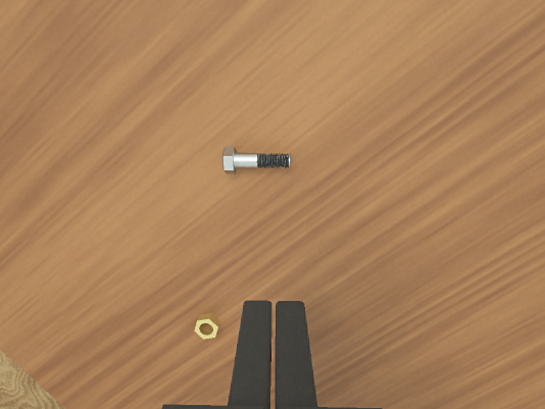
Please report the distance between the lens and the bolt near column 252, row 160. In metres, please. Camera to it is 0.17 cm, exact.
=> Roughly 0.17 m. The 0.17 cm figure must have the wrong number or unit.
